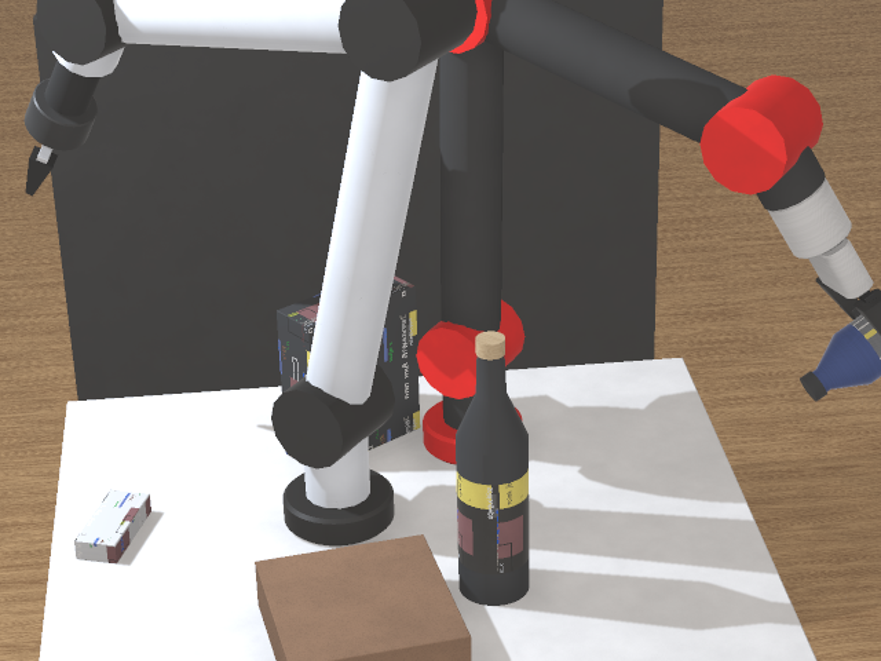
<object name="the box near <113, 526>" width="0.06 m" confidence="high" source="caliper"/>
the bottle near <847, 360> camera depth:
2.37 m
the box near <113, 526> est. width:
0.06 m
